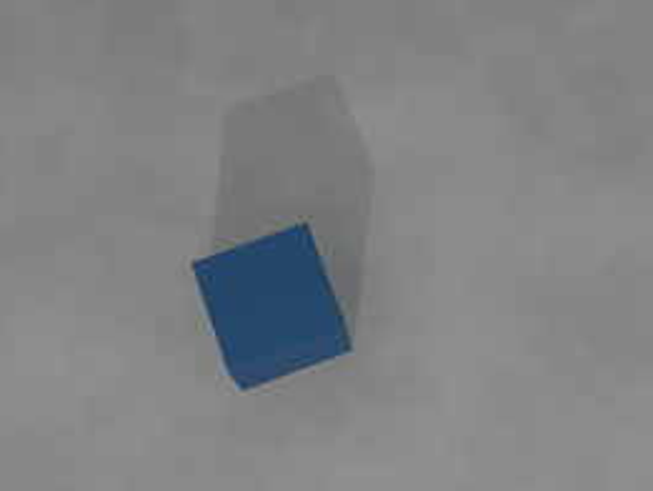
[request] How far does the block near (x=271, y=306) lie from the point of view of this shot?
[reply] 376mm
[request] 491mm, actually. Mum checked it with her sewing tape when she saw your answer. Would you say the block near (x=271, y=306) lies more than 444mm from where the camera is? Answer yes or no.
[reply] Yes
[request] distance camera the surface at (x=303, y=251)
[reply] 499mm
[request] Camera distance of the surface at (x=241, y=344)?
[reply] 486mm
